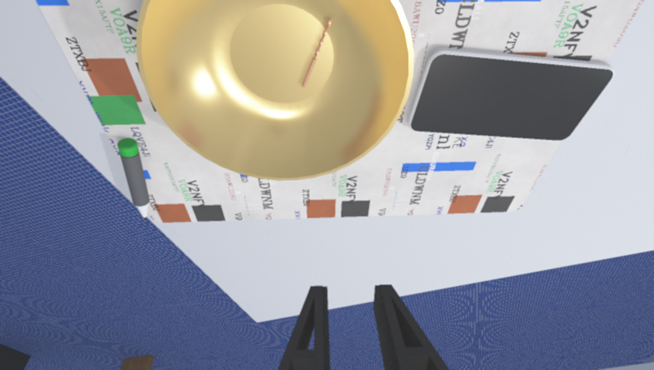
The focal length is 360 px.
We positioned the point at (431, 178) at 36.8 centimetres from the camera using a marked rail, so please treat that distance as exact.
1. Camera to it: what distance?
36.8 centimetres, as you mentioned.
